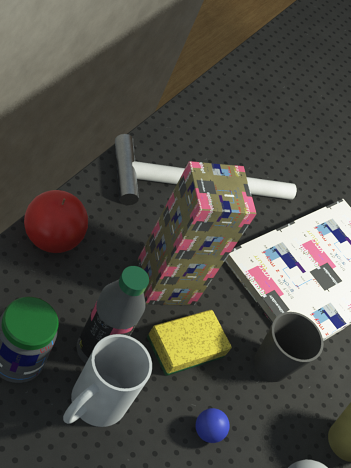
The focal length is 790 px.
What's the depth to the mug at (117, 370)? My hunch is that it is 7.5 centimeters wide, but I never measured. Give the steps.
Physical span: about 6.5 cm
Endpoints: (82, 371), (134, 398)
Span in the image = sqrt((134 - 82)^2 + (398 - 371)^2) = 59 px
Depth = focal length * physical span / span in the image = 790 * 6.5 / 59 = 87.0 cm
